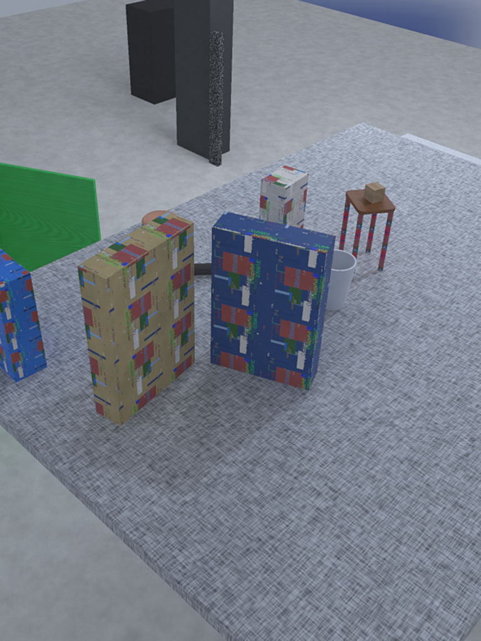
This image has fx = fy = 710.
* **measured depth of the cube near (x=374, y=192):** 56 in.
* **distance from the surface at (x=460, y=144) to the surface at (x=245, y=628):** 142 in.
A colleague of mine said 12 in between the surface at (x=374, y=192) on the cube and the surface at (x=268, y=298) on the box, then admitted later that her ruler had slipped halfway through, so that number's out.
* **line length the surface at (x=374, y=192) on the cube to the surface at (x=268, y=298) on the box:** 17 in.
